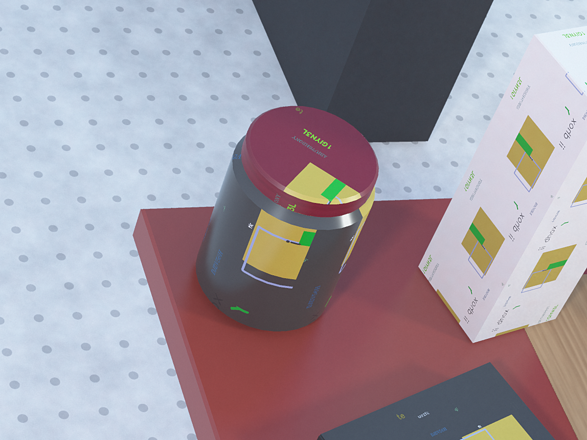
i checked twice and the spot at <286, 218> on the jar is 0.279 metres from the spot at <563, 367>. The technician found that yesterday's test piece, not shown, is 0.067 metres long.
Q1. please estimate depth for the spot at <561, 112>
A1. It's 1.072 metres away.

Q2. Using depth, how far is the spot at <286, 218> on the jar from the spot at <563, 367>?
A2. It's 0.279 metres, as stated.

